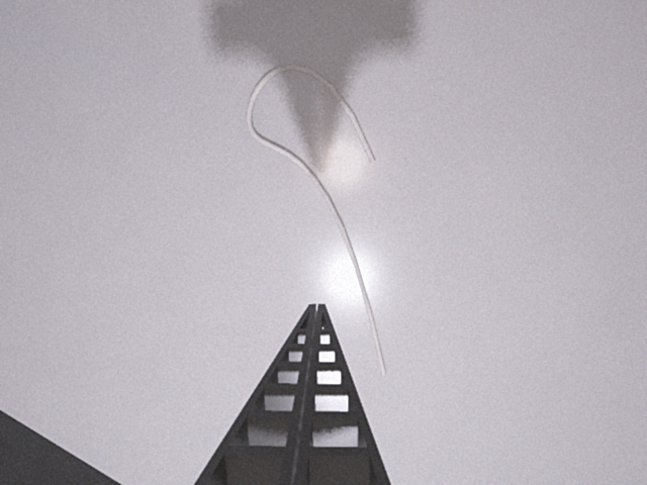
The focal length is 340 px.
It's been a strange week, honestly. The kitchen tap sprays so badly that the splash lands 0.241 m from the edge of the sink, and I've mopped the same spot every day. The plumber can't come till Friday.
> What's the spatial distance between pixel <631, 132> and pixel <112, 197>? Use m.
0.39 m
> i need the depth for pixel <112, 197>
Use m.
0.272 m
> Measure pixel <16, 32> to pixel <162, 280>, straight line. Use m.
0.206 m
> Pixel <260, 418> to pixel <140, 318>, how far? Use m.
0.261 m
